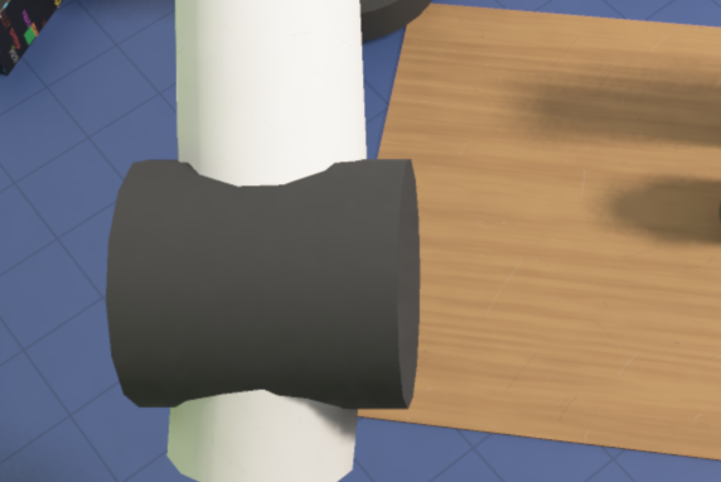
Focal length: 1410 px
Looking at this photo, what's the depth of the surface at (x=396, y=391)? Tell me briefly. Somewhere near 50.5 cm.
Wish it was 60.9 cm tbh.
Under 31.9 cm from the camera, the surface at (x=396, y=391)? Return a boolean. false
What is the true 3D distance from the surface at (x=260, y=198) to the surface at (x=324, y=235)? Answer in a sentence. I'd say 2.9 cm.
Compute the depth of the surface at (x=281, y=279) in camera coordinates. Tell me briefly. 49.1 cm or so.
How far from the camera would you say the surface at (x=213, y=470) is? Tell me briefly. Looks like 52.2 cm.
